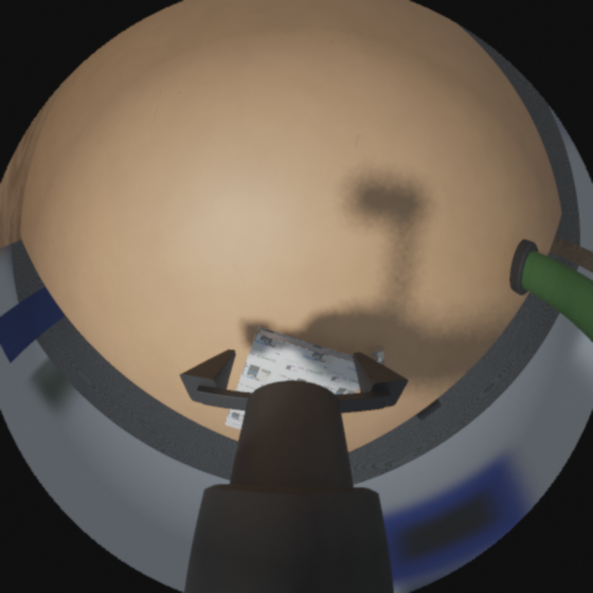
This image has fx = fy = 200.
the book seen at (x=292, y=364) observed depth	19.8 centimetres
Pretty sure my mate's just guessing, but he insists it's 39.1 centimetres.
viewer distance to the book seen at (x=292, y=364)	19.8 centimetres
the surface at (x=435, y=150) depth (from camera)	11.9 centimetres
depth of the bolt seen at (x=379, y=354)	19.5 centimetres
